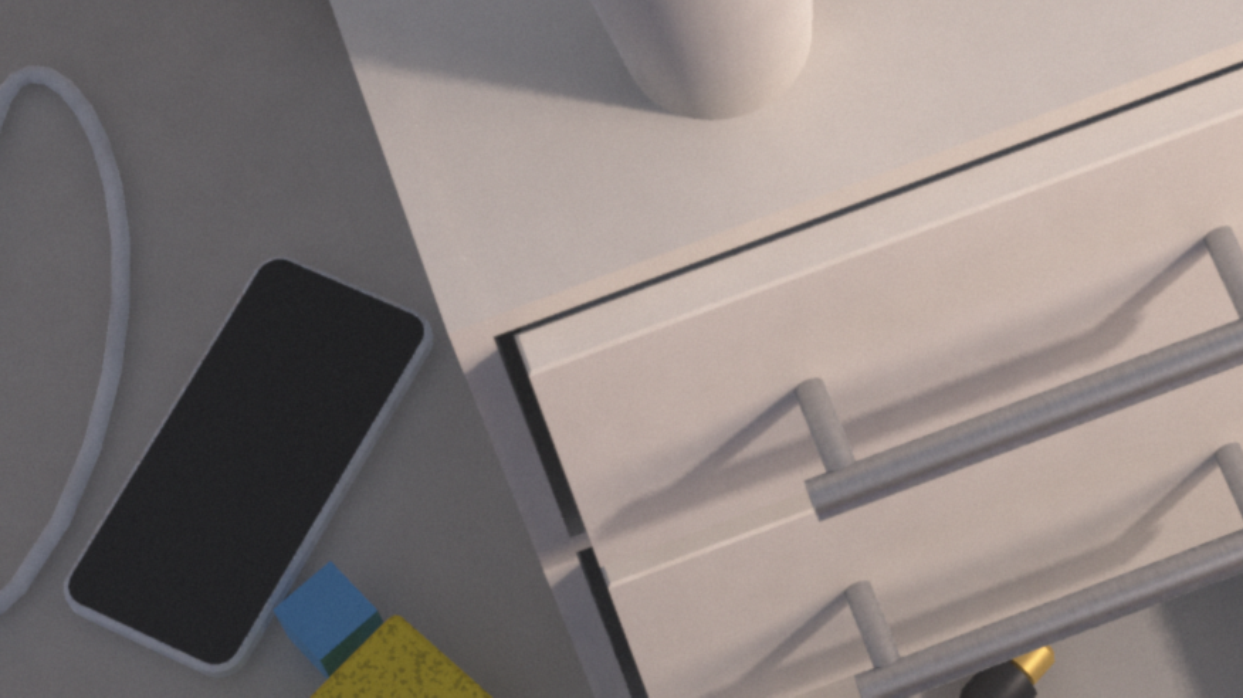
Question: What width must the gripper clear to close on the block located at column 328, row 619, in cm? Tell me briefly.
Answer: roughly 3cm

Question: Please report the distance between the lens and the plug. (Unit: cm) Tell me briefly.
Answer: Close to 136cm.

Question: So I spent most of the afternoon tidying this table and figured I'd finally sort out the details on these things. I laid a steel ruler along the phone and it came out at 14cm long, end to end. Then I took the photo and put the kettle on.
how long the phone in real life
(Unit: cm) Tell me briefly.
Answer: From what you told me, 14cm.

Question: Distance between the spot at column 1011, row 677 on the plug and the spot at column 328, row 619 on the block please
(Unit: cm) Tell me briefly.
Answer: Straight line: 22cm.

